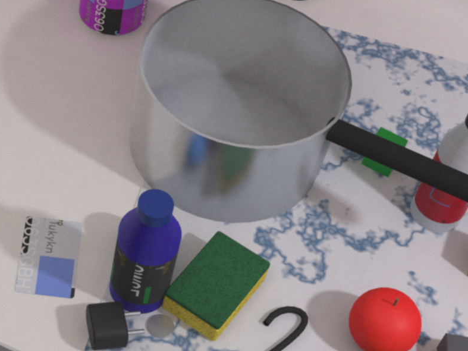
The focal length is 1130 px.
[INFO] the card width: 5.3 cm
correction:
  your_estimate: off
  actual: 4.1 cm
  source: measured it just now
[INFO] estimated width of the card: 4.1 cm
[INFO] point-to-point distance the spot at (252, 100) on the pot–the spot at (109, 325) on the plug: 25.8 cm
